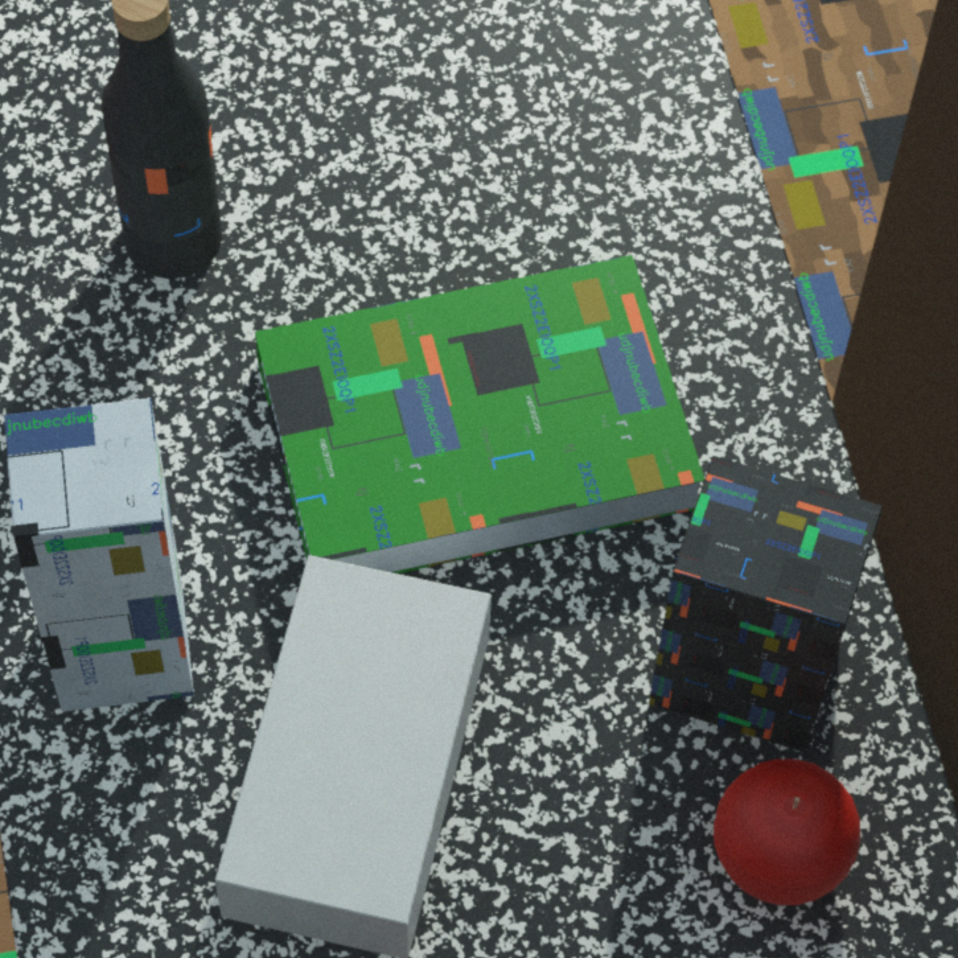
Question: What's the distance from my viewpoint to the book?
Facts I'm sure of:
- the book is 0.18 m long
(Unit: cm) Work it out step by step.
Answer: Physical span = 18.0 cm (given)
Edges: (283, 461), (672, 378)
Span in the image = √((672 - 283)² + (461 - 378)²) = 398 px
Focal length ≈ 2830 px
Distance from the camera = focal length × physical span / span in the image = 2830 × 18.0 / 398 = 128.0 cm
